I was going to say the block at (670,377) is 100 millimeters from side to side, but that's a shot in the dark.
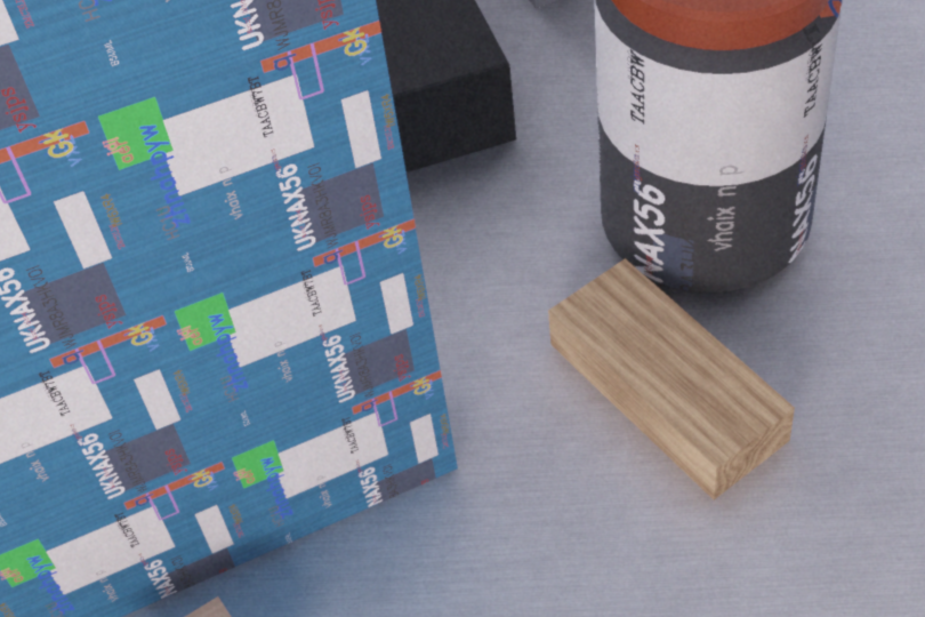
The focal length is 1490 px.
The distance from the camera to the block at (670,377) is 492 millimeters.
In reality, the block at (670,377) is 39 millimeters wide.
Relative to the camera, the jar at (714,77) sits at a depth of 452 millimeters.
